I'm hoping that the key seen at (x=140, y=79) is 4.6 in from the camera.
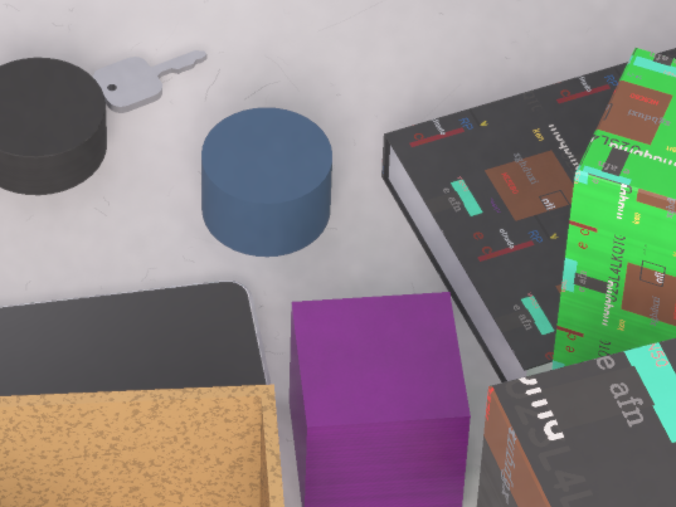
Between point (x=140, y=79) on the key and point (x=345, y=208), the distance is 4.2 in.
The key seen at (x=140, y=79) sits 52.4 in from the camera.
